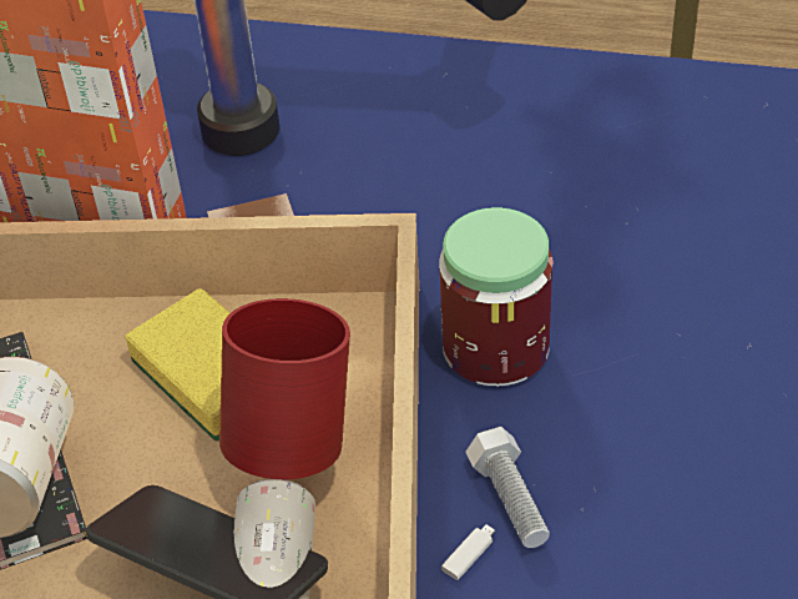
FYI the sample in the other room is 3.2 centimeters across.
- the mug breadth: 8.2 centimeters.
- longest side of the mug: 12.2 centimeters.
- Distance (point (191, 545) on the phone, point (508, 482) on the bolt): 21.8 centimeters.
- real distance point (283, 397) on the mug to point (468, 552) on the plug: 16.6 centimeters.
